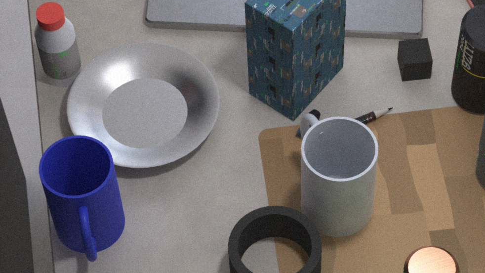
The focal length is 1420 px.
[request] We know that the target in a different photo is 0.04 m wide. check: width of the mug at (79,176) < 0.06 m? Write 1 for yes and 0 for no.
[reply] 0
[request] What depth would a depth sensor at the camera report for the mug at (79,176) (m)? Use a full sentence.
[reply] Seen from the camera, the mug at (79,176) lies at a depth of 1.51 m.
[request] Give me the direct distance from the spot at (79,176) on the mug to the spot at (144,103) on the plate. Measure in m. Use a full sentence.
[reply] The distance from the spot at (79,176) on the mug to the spot at (144,103) on the plate is 0.14 m.
